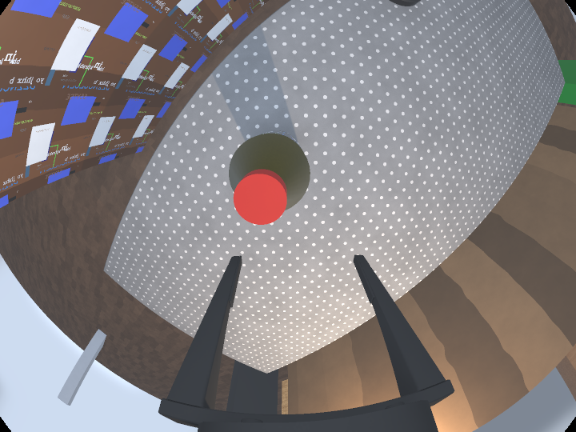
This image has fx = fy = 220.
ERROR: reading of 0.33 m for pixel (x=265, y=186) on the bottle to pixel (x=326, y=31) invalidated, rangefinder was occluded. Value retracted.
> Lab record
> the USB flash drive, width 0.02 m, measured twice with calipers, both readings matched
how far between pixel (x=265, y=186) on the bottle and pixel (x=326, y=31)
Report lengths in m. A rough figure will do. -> 0.29 m.
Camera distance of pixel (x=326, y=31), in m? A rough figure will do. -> 0.23 m.
